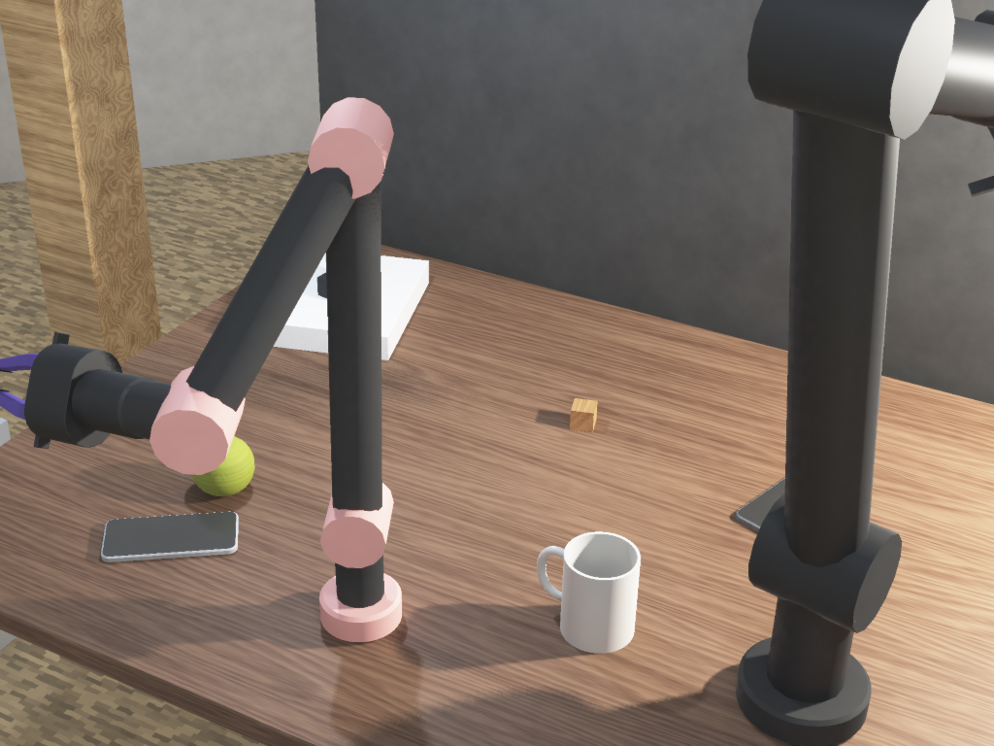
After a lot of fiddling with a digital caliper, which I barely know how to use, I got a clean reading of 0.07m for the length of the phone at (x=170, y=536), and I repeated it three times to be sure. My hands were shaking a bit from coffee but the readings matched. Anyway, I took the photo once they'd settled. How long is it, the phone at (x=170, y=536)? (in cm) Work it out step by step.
Physical size = 7.0 cm (given)
No estimate is needed, so the answer is 7.0 cm.
